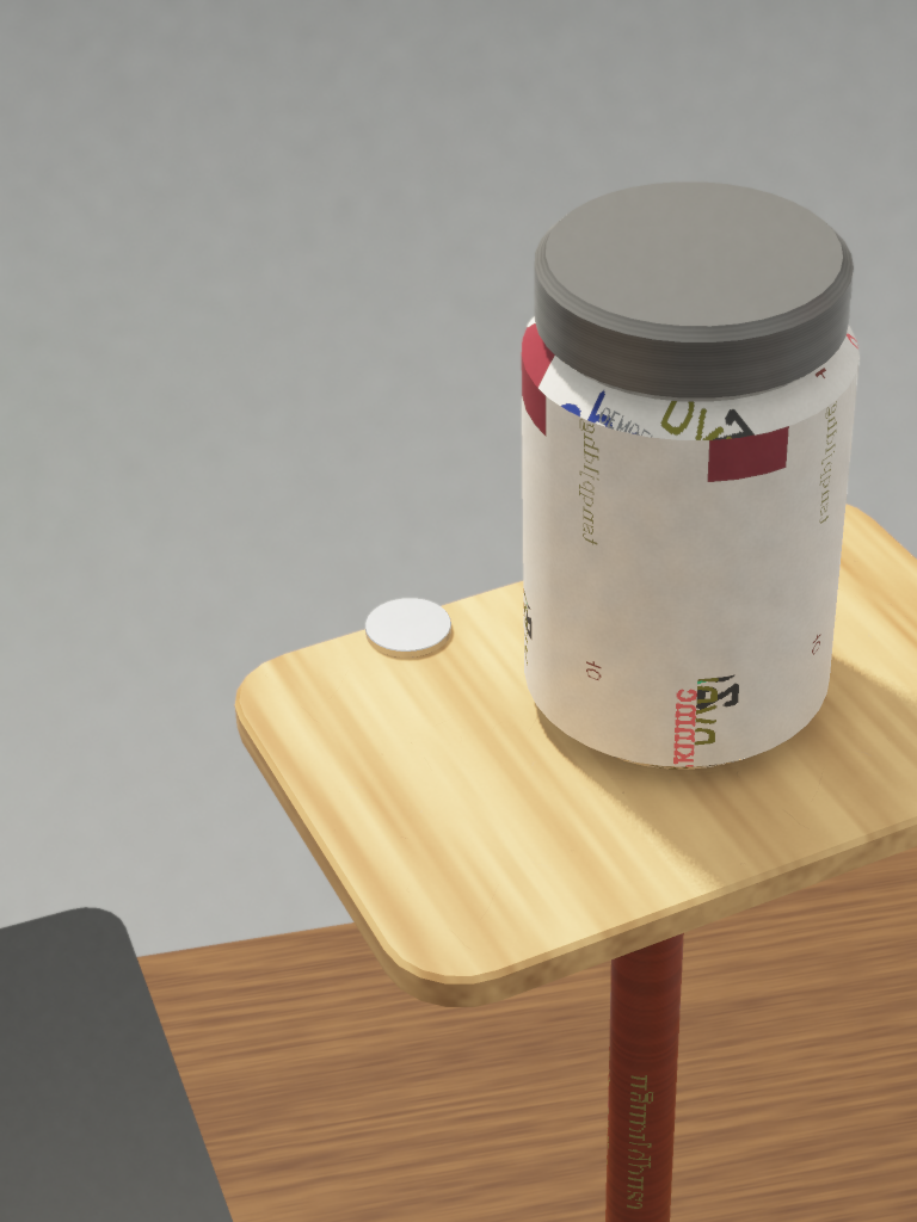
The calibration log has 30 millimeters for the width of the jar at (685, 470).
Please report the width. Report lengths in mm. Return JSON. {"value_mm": 30}
